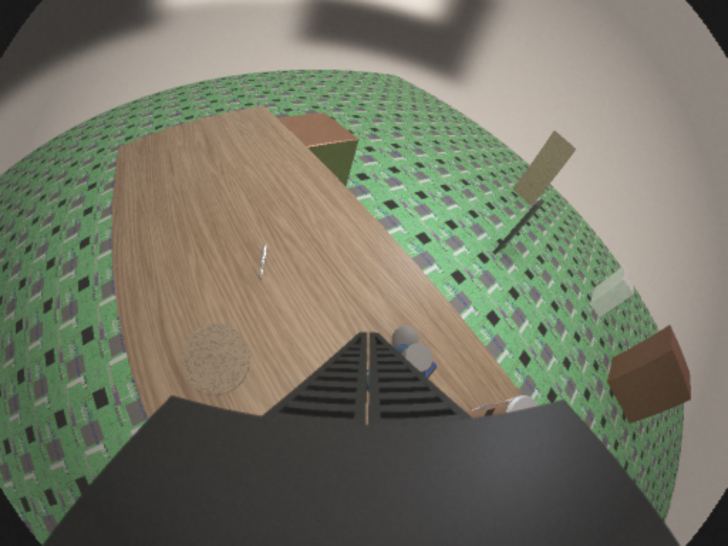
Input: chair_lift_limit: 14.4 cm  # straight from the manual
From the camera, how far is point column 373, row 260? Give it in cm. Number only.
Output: 46.3
